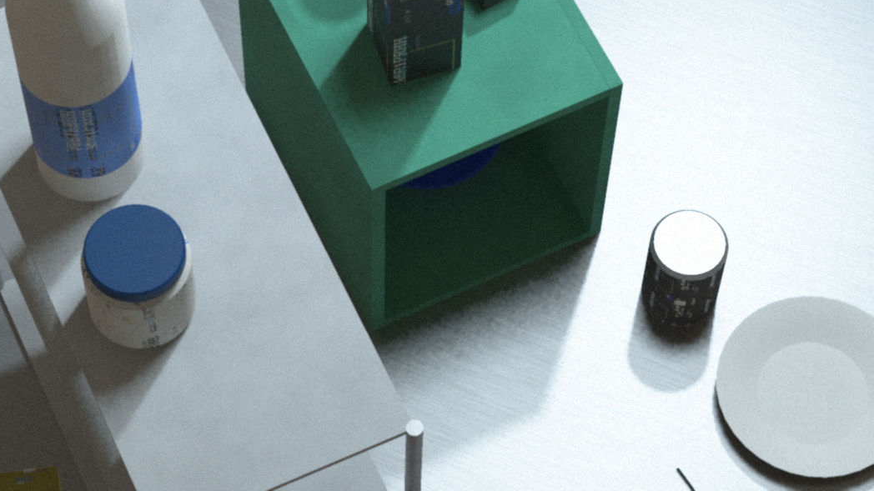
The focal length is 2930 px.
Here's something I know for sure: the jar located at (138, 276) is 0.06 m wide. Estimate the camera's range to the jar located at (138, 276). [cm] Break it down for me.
Actual size = 6.0 cm (given)
Edges: (84, 287), (192, 265)
Size in pixels = sqrt((192 - 84)^2 + (287 - 265)^2) = 110 px
Distance from the camera = focal length * actual size / size in pixels = 2930 * 6.0 / 110 = 159.8 cm
